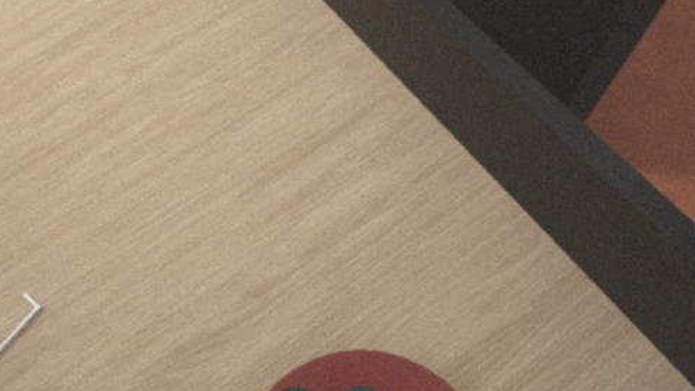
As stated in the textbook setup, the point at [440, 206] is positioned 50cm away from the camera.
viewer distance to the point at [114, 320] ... 48cm.
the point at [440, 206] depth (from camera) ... 50cm.
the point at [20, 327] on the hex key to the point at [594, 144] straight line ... 48cm.
